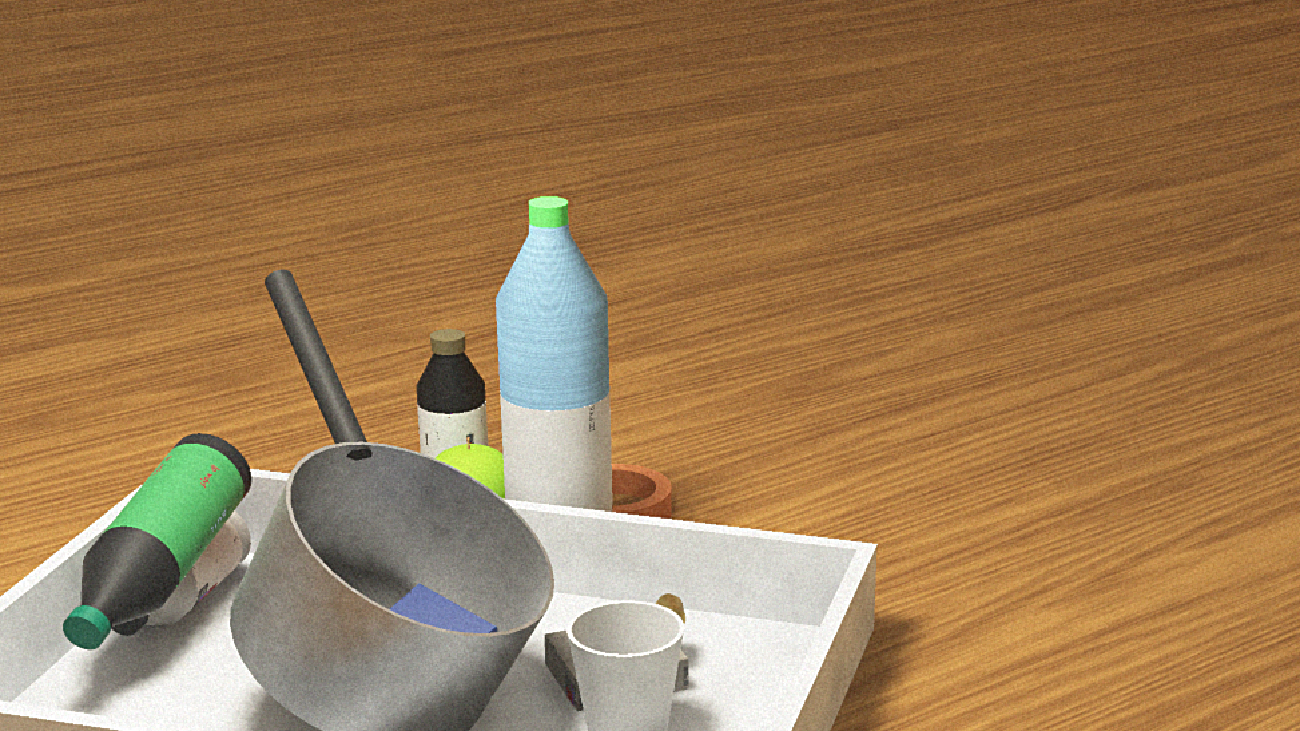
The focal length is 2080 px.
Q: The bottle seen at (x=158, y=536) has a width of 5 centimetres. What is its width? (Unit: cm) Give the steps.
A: True size ≈ 5.0 cm (given)
So the width is 5.0 cm.
